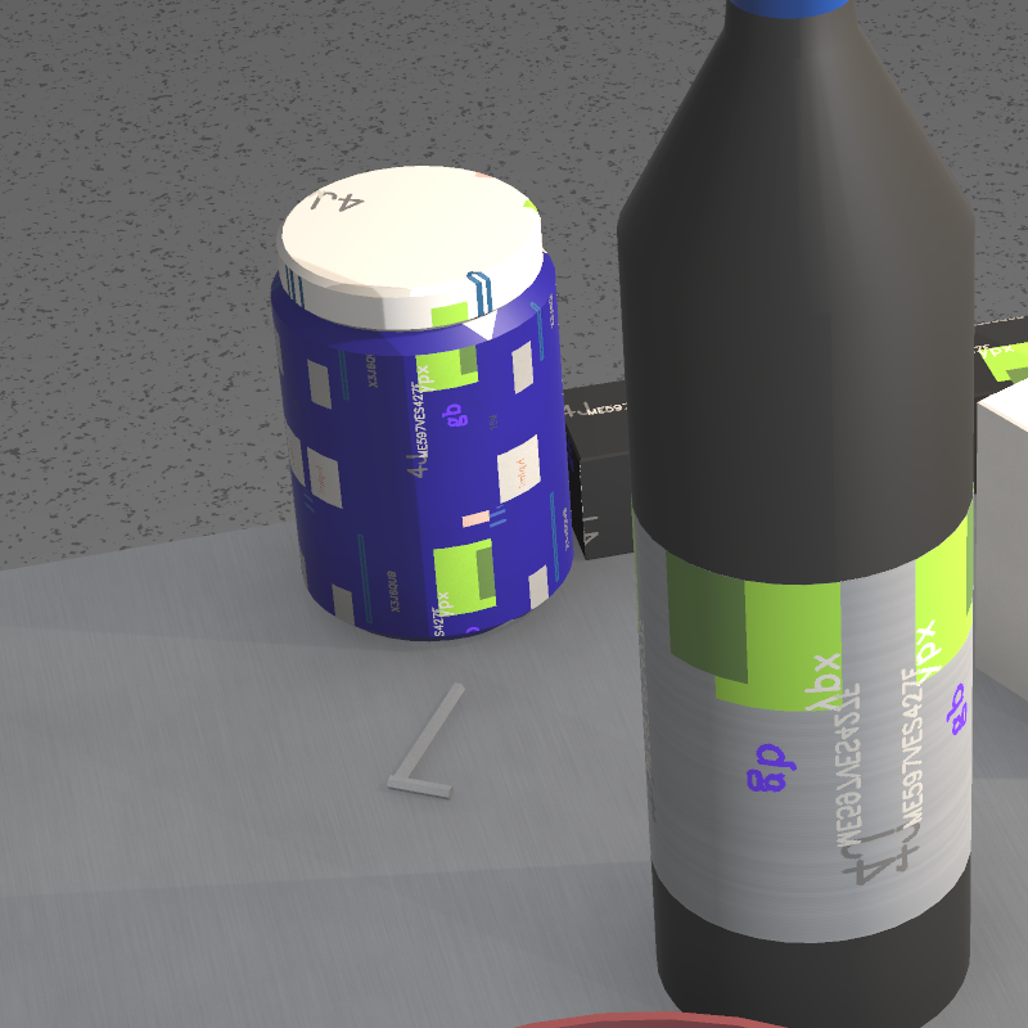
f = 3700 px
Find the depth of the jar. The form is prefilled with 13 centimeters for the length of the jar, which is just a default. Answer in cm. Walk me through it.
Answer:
True size ≈ 14.8 cm
Edge pixels: (399, 168), (452, 639)
Size in pixels = sqrt((452 - 399)^2 + (639 - 168)^2) = 474 px
Distance = focal length * true size / size in pixels = 3700 * 14.8 / 474 = 115.5 cm
